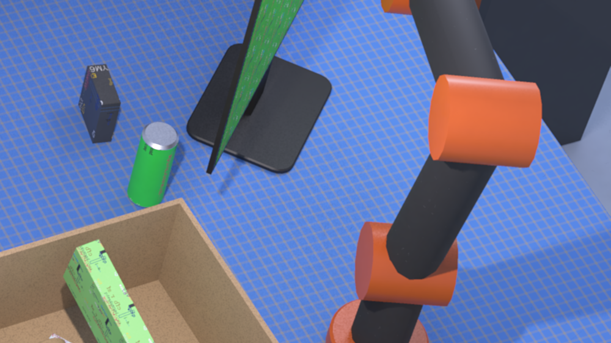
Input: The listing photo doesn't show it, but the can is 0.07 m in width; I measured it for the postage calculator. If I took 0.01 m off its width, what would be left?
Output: That comes to 0.06 m.
